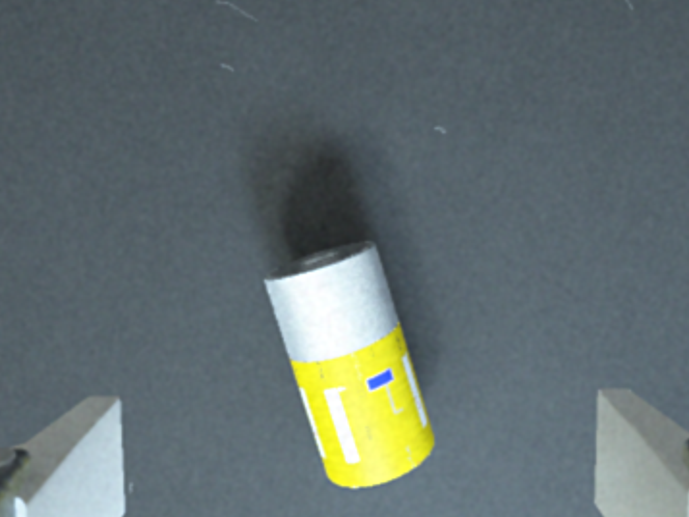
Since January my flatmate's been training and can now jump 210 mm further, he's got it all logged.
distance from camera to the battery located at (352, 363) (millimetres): 179
